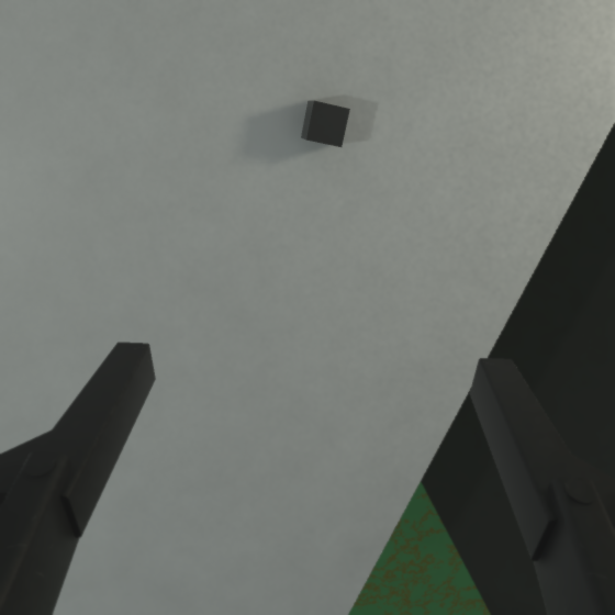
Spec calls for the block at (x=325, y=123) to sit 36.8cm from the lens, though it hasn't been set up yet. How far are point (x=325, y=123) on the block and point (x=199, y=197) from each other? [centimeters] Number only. 9.7
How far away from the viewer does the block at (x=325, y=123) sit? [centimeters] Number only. 30
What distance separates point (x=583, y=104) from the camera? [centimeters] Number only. 34.5
